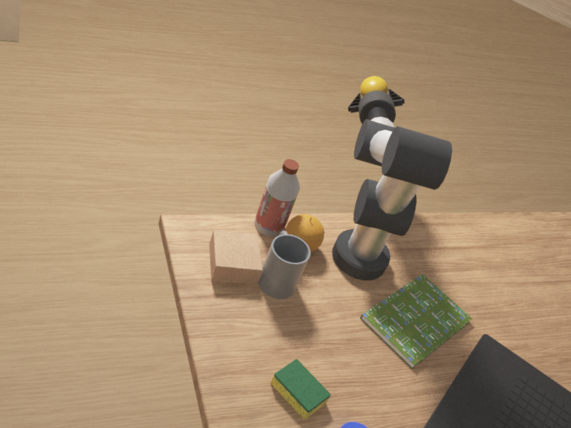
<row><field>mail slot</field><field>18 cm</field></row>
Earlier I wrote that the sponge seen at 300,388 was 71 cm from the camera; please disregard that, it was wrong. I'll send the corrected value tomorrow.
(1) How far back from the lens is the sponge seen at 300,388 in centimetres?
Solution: 121 cm
